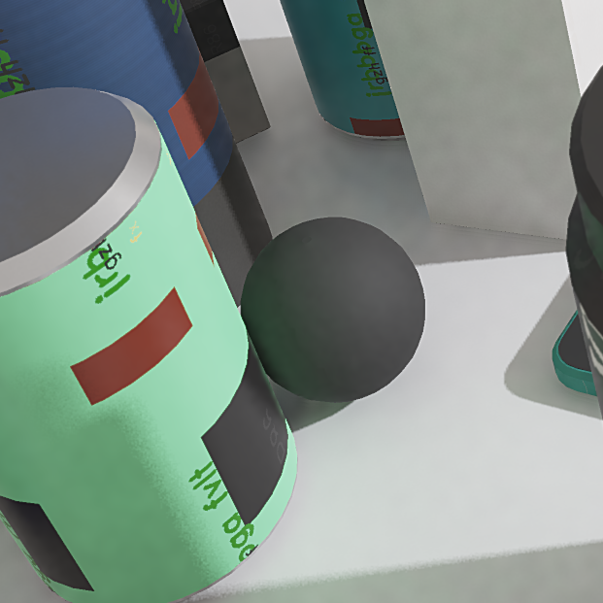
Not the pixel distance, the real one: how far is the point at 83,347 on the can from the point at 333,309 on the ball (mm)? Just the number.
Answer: 78
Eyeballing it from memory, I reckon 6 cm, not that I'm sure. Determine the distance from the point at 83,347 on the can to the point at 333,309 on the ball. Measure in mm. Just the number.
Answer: 78
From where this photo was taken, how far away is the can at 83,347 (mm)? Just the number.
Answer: 286
